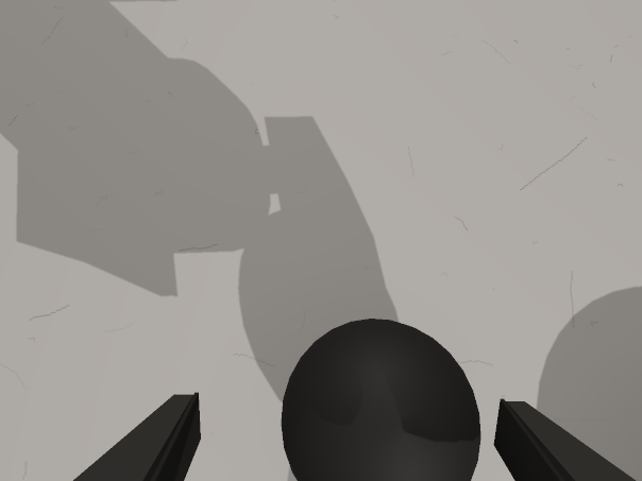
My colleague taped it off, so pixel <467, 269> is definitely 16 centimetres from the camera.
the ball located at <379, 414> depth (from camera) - 9 centimetres
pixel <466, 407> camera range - 10 centimetres
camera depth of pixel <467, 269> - 16 centimetres
